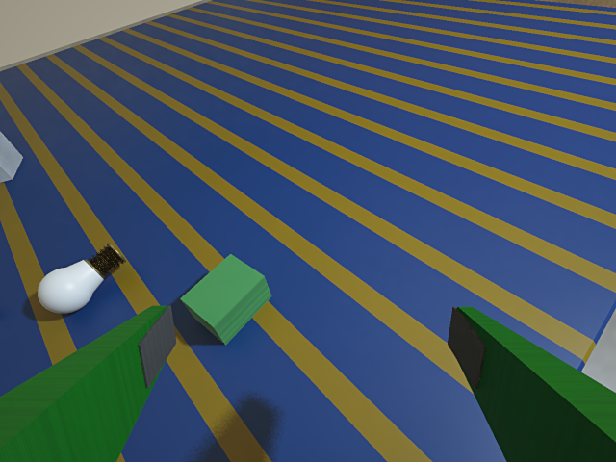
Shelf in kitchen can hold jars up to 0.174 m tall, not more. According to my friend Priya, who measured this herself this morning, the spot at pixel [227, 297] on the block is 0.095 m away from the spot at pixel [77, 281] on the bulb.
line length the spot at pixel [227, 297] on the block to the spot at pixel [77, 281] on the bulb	0.095 m
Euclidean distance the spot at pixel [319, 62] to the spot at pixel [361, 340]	0.373 m
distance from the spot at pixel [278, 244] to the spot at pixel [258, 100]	0.218 m
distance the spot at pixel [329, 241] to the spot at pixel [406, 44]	0.344 m
